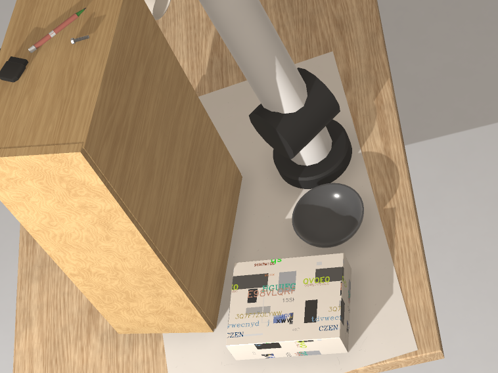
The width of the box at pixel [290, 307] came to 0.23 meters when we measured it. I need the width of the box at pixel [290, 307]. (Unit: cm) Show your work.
True span ~ 23.0 cm, as given
There's nothing to calculate: the width is 23.0 cm.
